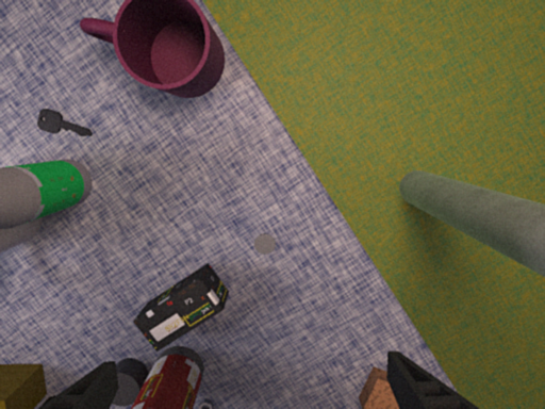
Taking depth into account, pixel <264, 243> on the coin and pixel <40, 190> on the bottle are 187 mm apart.
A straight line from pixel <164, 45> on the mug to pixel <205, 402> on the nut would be 345 mm long.
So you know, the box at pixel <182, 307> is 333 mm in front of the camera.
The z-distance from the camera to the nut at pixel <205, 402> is 390 mm.
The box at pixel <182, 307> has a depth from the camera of 333 mm.
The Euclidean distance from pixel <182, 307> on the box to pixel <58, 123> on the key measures 198 mm.
